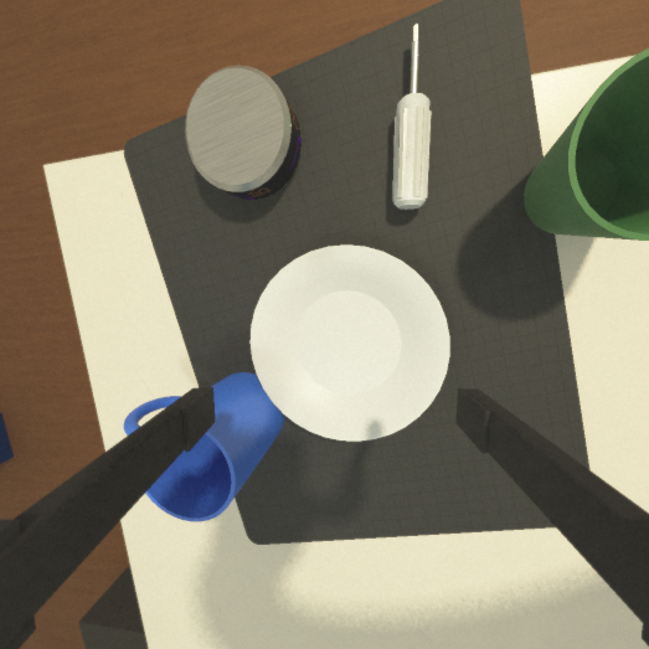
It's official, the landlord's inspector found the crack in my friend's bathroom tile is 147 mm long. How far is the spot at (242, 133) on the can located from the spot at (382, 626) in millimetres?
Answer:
483 mm
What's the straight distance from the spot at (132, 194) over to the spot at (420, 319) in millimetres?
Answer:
289 mm
